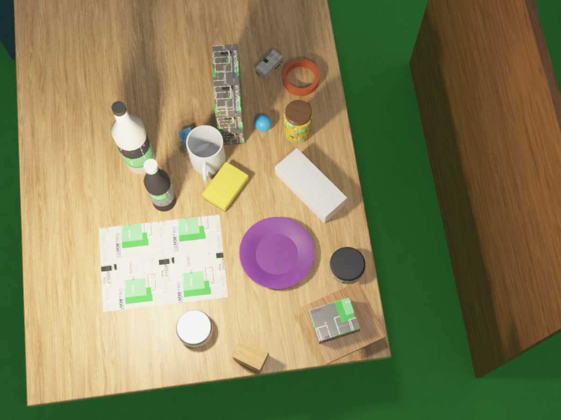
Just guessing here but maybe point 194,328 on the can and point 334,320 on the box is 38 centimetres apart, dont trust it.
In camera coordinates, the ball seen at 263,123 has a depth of 206 centimetres.
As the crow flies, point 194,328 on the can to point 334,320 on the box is 34 centimetres.
